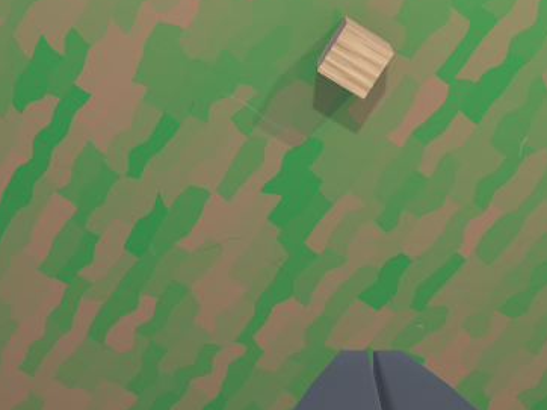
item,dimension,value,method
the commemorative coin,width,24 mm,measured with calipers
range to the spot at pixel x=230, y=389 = 454 mm.
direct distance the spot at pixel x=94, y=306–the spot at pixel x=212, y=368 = 79 mm.
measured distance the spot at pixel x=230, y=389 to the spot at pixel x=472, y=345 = 147 mm.
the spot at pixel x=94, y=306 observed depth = 438 mm.
